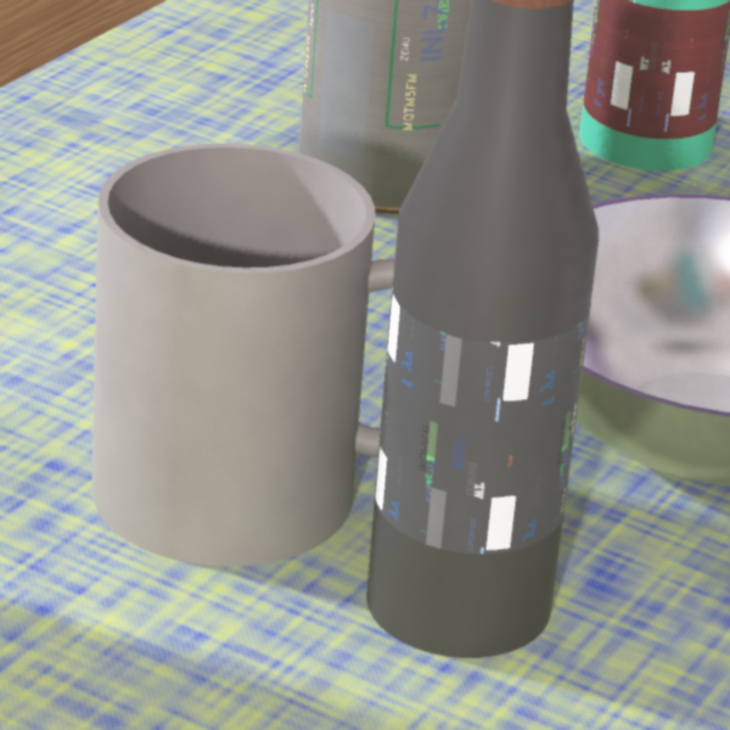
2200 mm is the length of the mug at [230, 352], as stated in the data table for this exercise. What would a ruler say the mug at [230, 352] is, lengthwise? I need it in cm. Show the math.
2200 mm can't be right, so I'll go by the picture.
Depth ≈ 88.3 cm
Edge pixels: (239, 565), (248, 145)
Span in the image = √((248 - 239)² + (565 - 145)²) = 420 px
Focal length ≈ 2700 px
Actual span = depth · span in the image / focal length = 88.3 · 420 / 2700 = 13.7 cm
